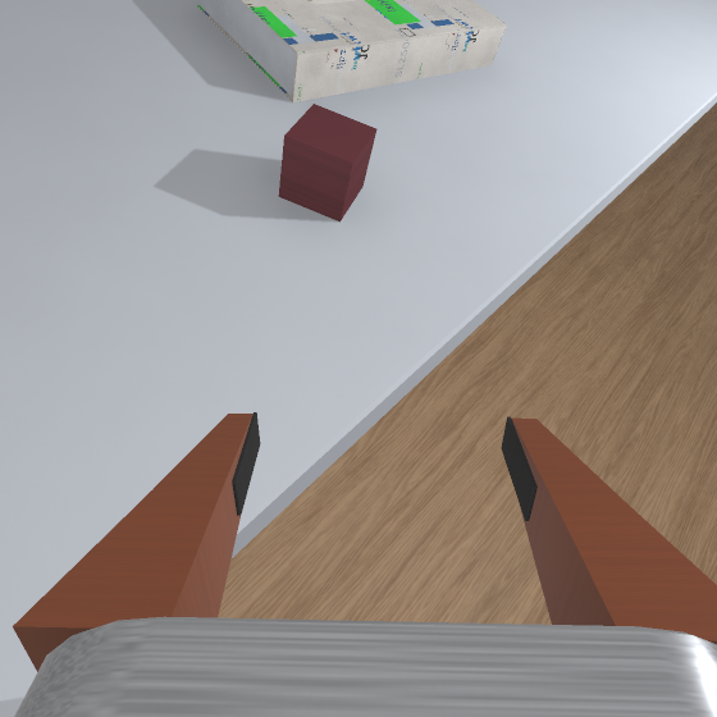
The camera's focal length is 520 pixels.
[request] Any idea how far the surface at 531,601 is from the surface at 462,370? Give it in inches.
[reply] Around 18.6 inches.
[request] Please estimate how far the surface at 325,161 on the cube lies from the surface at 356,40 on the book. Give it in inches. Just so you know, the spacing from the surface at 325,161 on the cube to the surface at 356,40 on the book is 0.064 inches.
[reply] It looks closer to 5.6 inches, so I'd double-check that 0.064 inches.
